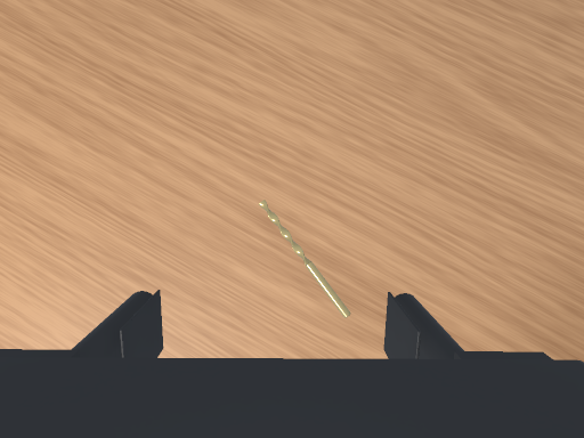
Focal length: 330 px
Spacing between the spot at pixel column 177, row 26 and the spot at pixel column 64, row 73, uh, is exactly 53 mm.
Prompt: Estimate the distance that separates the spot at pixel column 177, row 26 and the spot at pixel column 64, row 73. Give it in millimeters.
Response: 53 mm

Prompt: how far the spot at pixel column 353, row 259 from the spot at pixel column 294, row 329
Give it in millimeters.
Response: 35 mm

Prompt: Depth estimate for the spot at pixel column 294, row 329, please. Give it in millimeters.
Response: 129 mm

